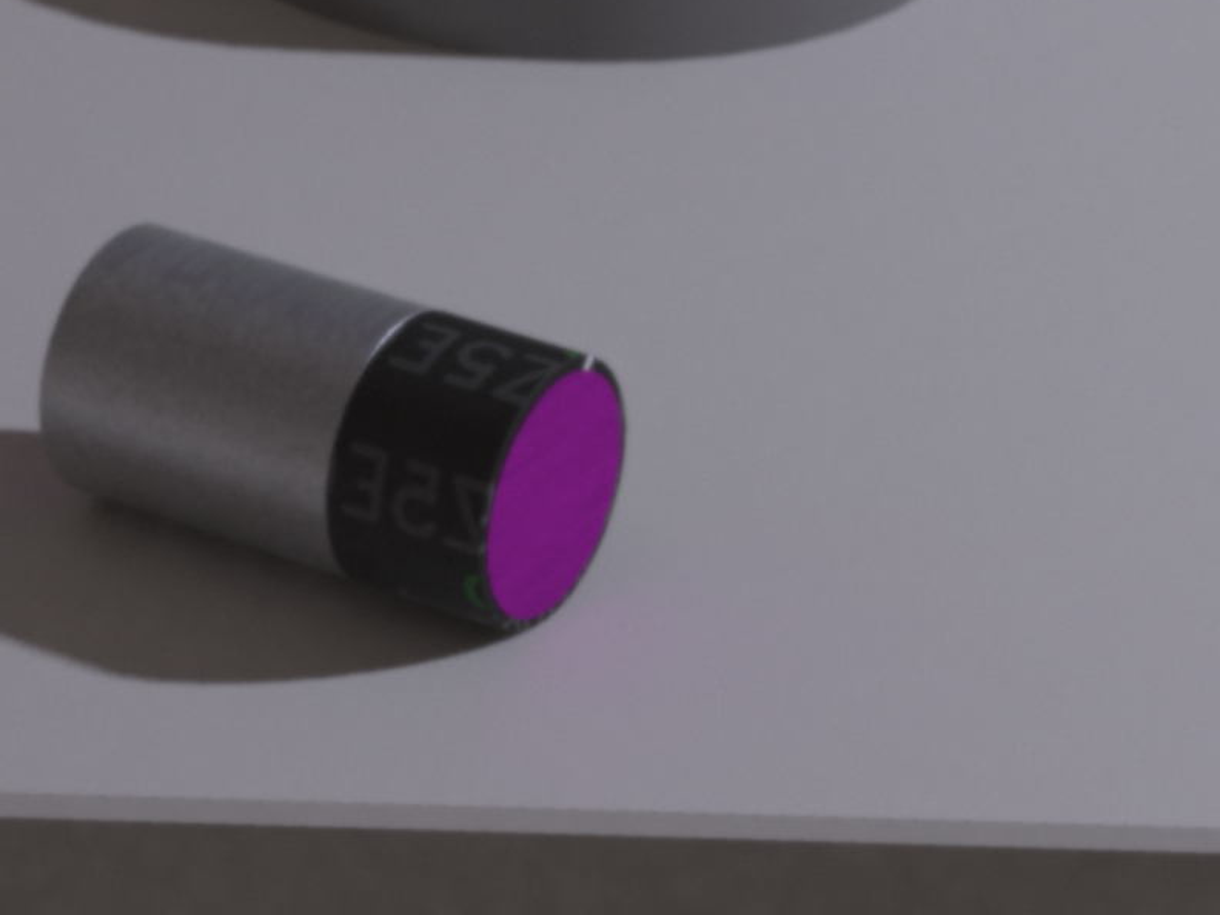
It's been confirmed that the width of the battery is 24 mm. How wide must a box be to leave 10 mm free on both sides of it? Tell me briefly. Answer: It works out to 44 mm.
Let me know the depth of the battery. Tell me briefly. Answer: The depth of the battery is 543 mm.
